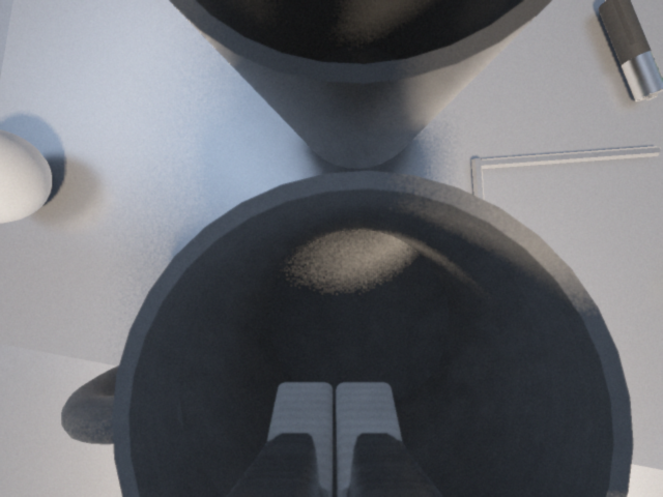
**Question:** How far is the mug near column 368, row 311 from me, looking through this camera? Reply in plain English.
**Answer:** That's 6.6 inches.

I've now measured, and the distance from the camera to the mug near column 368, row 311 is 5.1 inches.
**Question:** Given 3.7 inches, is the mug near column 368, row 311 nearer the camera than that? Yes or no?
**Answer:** No

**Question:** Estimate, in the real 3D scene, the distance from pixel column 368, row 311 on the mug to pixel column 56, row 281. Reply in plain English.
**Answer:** It comes to 4.5 inches.

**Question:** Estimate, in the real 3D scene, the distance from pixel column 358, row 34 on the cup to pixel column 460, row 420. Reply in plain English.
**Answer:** 4.7 inches

